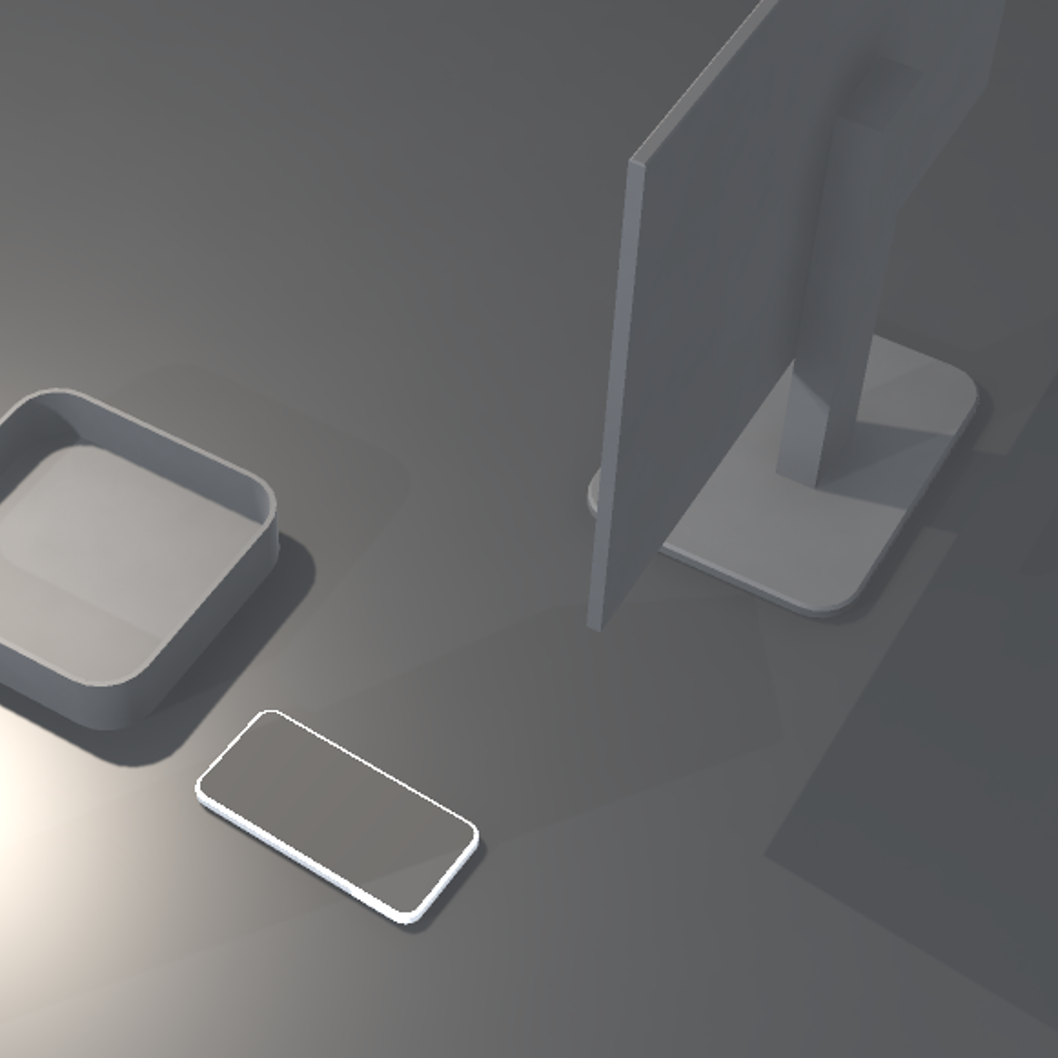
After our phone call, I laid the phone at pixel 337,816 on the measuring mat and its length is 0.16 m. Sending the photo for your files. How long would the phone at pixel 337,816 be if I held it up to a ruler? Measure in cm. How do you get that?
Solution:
Actual size = 16.0 cm (given)
Answer: 16.0 cm
